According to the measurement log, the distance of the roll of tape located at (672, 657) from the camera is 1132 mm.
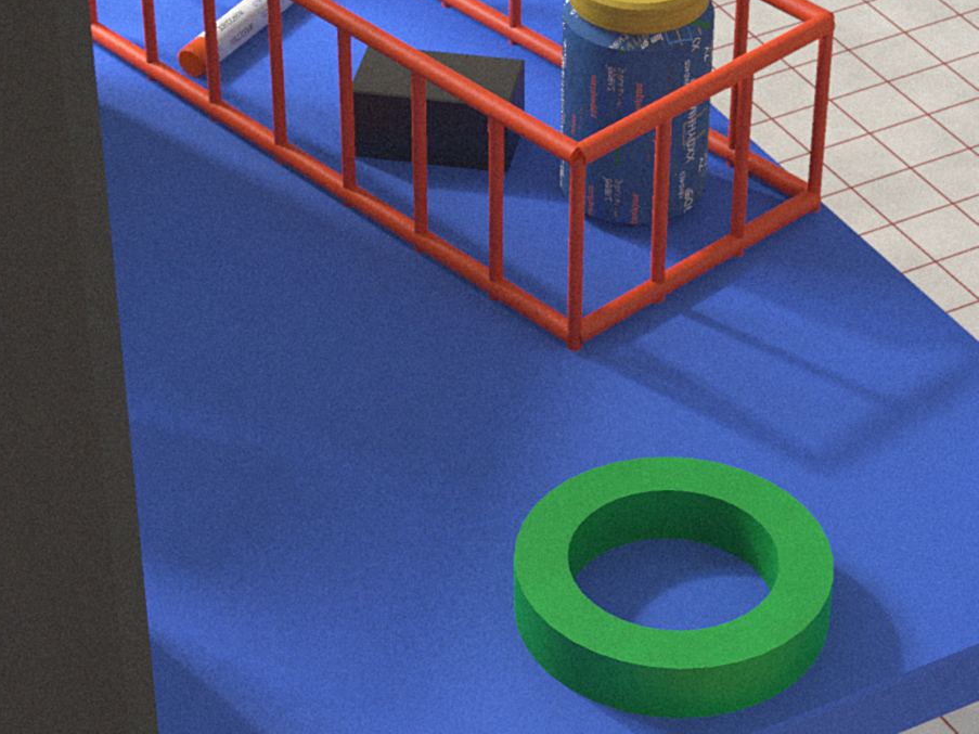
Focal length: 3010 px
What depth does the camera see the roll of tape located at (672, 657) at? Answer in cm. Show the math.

Distance = 113.2 cm (given)
Answer: 113.2 cm
